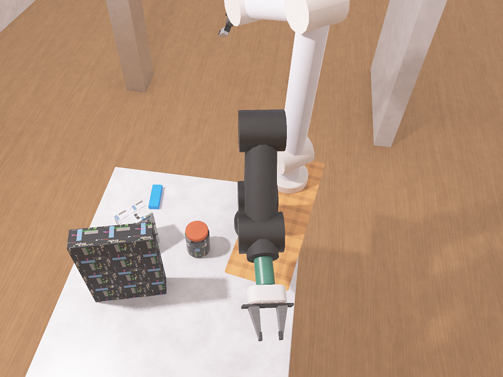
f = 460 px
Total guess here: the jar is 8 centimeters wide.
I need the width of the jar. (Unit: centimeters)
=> The jar: about 6.9 centimeters.
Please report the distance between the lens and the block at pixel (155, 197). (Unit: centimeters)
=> Roughly 154.6 centimeters from the viewpoint.
